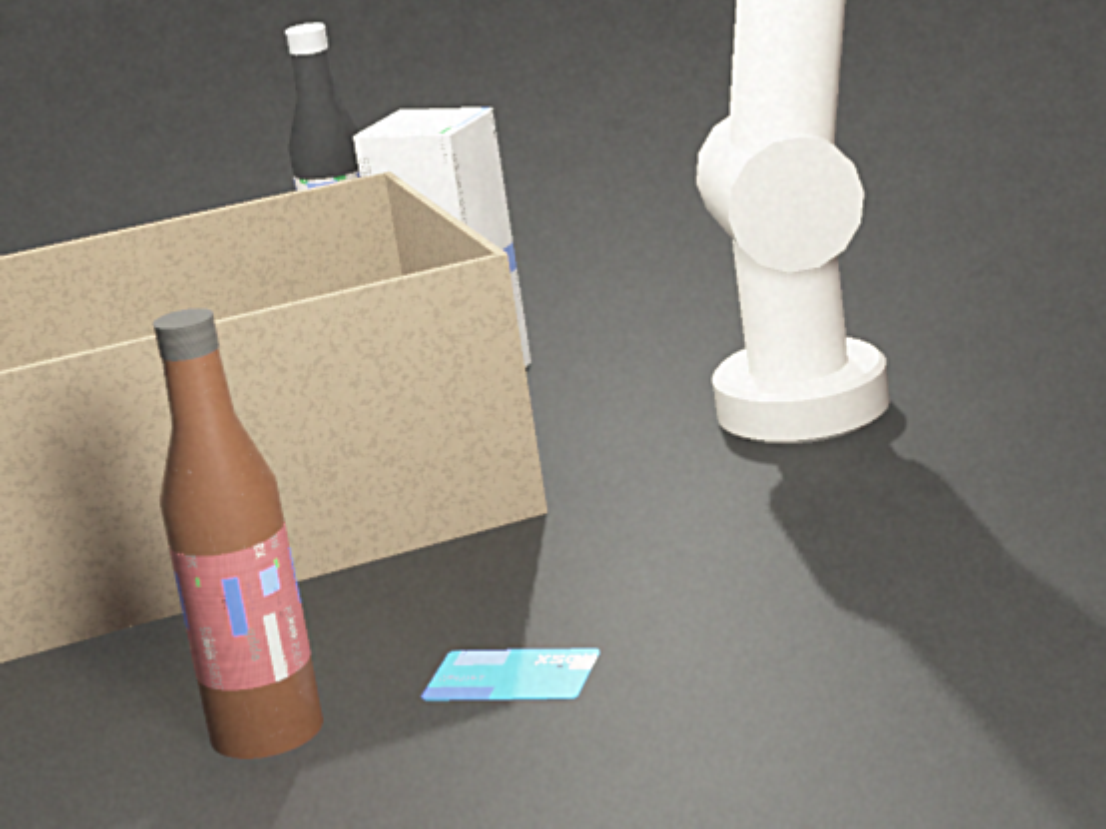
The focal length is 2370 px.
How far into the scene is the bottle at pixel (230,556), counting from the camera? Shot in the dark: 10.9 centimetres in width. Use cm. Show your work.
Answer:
True size ≈ 6.0 cm
Edge pixels: (167, 544), (285, 521)
Apparent size = sqrt((285 - 167)^2 + (544 - 521)^2) = 120 px
Distance = focal length * true size / apparent size = 2370 * 6.0 / 120 = 118.5 cm
